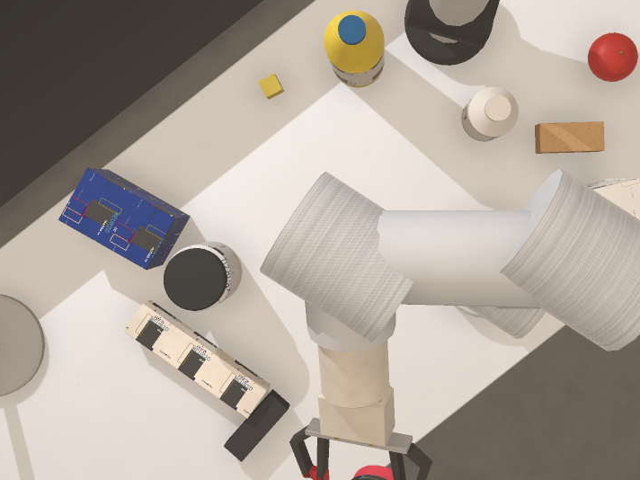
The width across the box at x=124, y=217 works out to 0.085m.
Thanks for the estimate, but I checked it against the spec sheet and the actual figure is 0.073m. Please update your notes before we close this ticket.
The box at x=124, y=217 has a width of 0.073m.
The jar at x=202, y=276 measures 0.087m across.
